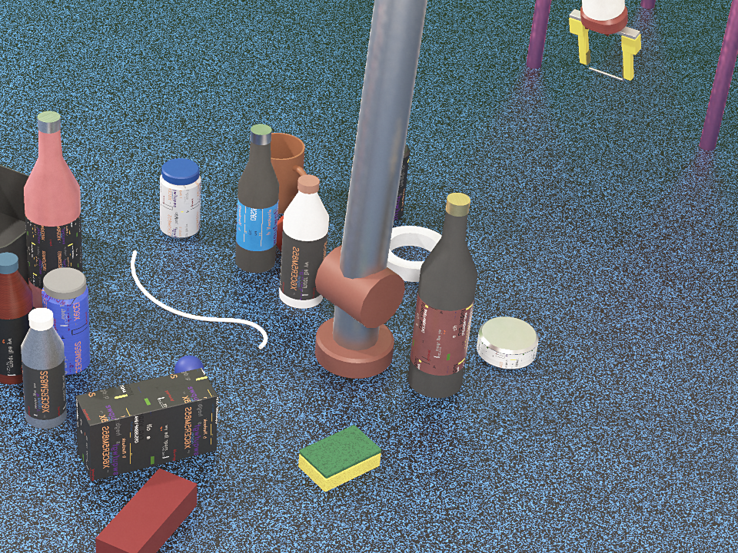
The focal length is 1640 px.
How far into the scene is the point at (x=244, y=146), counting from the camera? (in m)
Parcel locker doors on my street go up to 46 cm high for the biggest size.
Roughly 2.72 m.
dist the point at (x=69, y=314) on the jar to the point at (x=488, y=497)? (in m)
Roughly 0.6 m.
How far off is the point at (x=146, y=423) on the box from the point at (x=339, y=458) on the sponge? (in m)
Roughly 0.25 m.
